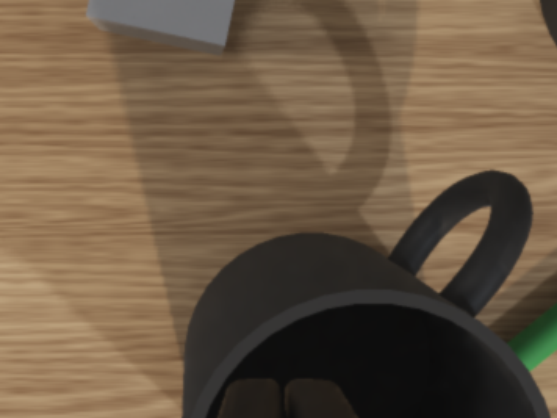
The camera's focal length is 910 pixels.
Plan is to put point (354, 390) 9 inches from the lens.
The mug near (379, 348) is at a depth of 12 inches.
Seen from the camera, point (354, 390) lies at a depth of 12 inches.
